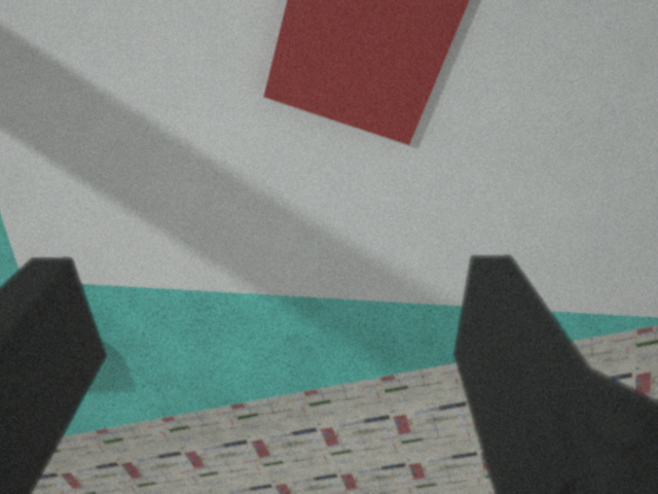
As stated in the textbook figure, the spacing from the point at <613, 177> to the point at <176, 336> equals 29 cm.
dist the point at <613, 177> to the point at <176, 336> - 29 cm
